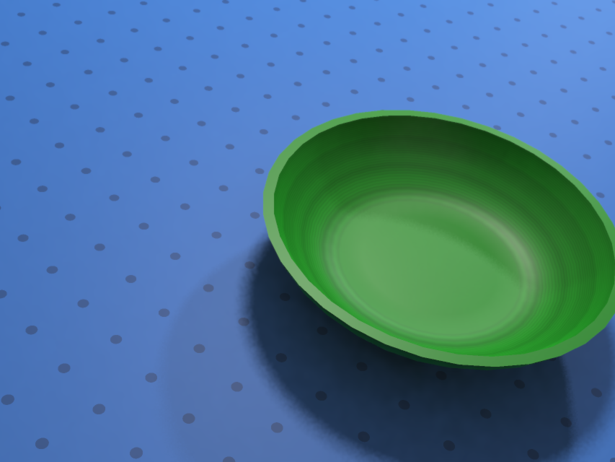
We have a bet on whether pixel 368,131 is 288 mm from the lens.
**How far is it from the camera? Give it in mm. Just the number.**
265

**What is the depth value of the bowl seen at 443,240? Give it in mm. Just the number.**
254

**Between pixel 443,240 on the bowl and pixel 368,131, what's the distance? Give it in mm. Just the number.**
42

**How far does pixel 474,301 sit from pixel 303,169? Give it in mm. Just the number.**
63

